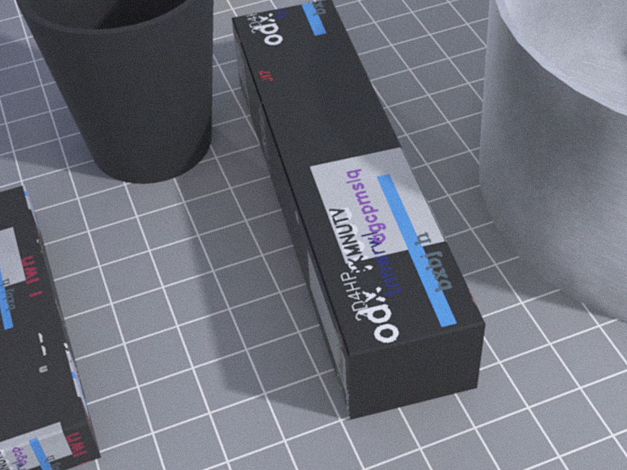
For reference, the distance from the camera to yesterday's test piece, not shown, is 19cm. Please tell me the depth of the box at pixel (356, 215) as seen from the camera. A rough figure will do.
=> 36cm.
